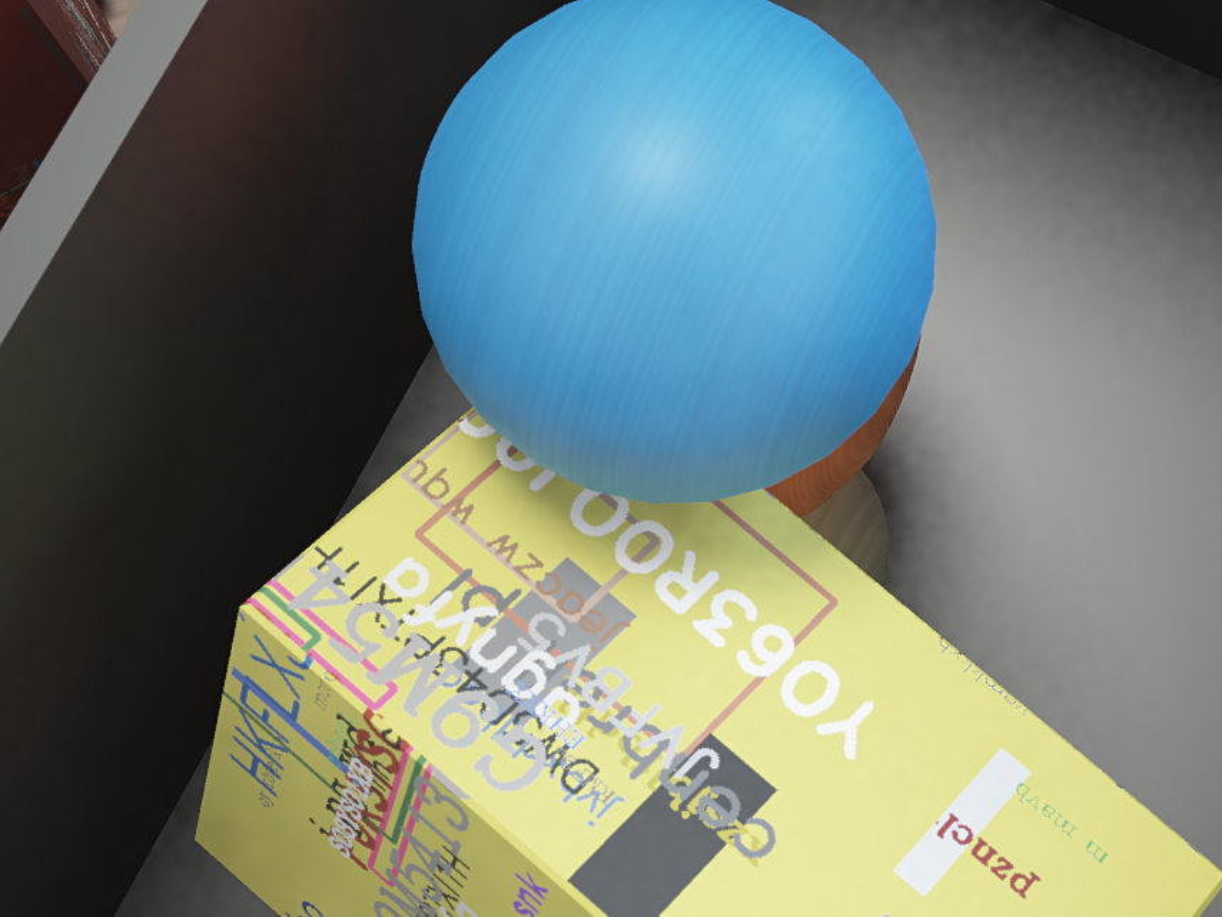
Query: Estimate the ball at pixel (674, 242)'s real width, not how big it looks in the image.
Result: about 6.6 cm
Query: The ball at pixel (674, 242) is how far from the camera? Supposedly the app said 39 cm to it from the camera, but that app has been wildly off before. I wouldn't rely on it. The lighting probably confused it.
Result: about 35.7 cm
